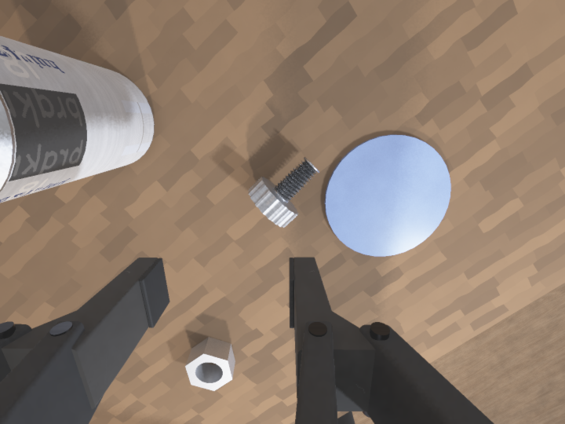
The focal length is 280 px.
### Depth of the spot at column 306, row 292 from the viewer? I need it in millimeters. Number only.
86

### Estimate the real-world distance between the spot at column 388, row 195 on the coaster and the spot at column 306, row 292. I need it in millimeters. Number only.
159

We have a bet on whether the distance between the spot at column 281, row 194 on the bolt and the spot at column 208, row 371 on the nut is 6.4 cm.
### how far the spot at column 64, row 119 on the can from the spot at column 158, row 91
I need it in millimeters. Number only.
95

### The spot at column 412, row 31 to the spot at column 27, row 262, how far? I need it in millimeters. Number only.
349

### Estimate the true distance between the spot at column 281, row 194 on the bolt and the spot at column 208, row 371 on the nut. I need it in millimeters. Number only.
193

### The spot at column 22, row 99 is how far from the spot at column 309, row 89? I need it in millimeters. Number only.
157

